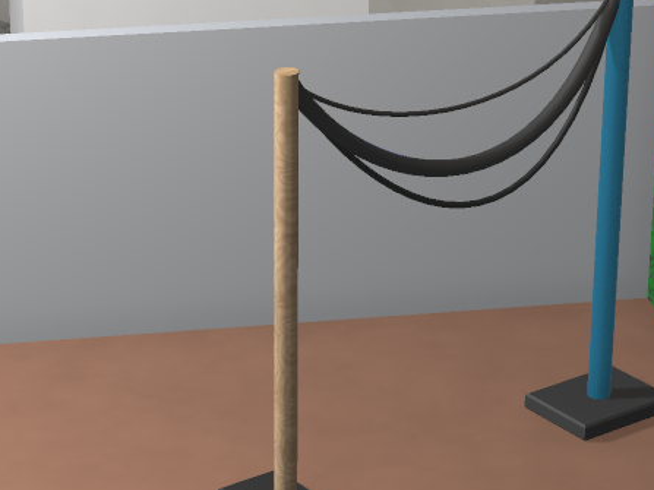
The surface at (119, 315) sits 2.29 meters from the camera.
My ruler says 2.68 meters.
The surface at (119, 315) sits 2.68 meters from the camera.
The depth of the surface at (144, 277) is 2.67 meters.
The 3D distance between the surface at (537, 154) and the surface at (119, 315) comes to 0.48 meters.
